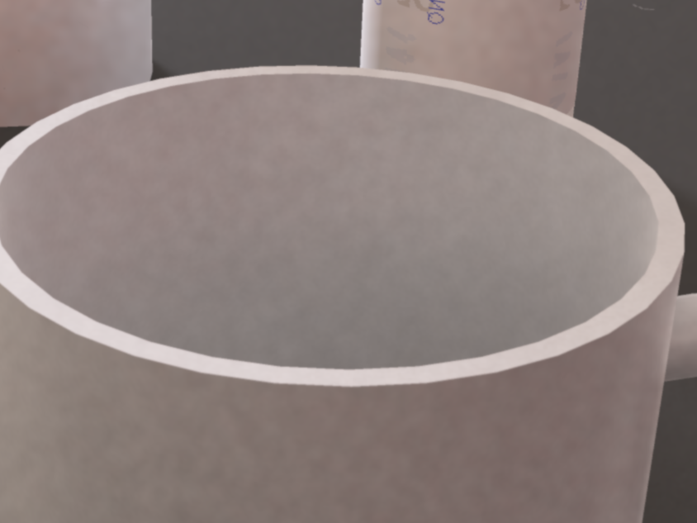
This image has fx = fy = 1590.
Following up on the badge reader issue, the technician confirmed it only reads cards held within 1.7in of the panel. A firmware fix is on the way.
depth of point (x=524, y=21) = 14.3in
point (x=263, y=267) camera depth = 9.4in
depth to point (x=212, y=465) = 6.3in
